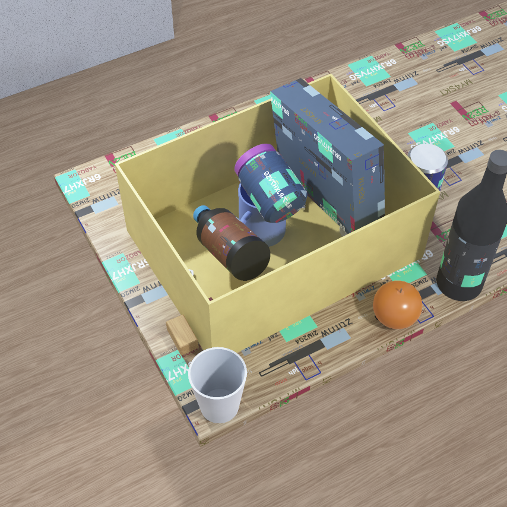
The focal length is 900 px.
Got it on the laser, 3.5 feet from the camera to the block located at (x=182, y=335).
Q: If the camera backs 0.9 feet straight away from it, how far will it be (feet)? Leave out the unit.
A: 4.4
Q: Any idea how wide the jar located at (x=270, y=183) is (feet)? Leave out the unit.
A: 0.2
